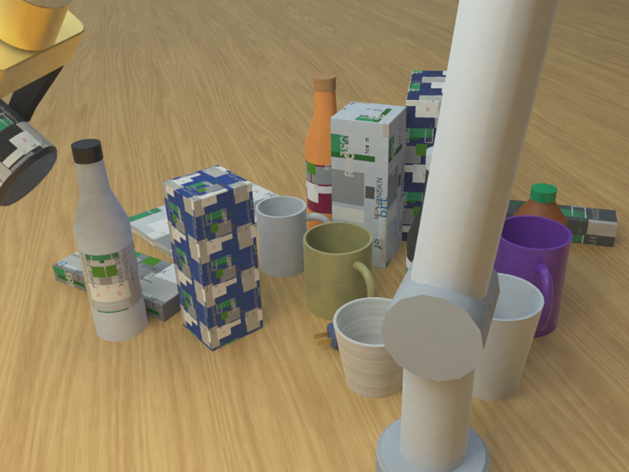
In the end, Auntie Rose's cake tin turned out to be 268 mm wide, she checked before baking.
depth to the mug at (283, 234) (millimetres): 866
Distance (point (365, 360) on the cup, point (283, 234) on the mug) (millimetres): 262
